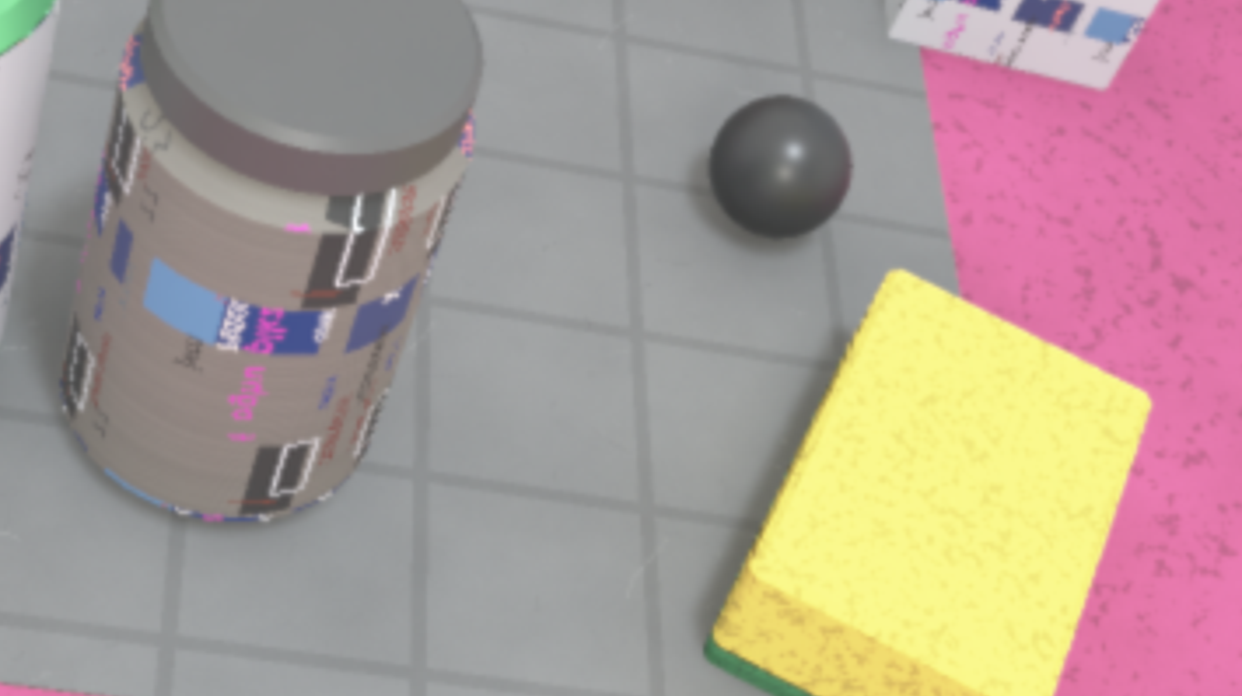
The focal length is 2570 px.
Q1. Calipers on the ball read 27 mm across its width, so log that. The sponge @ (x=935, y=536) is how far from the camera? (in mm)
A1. 437 mm

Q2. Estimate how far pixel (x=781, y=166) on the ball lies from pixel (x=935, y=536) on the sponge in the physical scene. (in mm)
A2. 91 mm

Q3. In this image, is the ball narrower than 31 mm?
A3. yes

